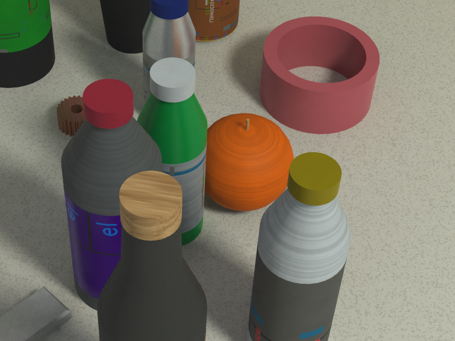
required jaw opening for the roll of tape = 0.096 metres.
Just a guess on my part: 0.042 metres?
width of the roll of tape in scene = 0.096 metres.
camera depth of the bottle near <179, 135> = 0.65 metres.
